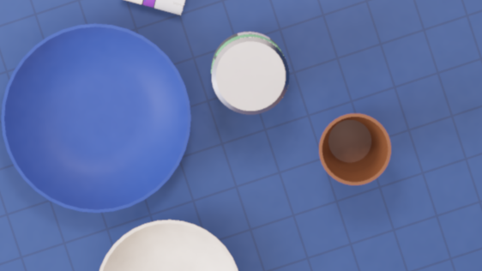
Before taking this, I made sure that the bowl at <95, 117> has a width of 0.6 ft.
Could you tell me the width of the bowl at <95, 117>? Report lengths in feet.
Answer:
0.6 ft.
